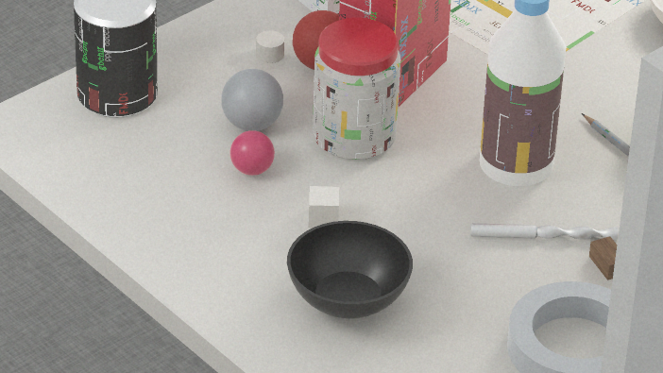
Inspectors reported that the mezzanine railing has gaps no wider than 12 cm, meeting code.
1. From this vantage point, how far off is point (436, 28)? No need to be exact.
approx. 255 cm
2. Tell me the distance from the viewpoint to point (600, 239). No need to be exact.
approx. 238 cm
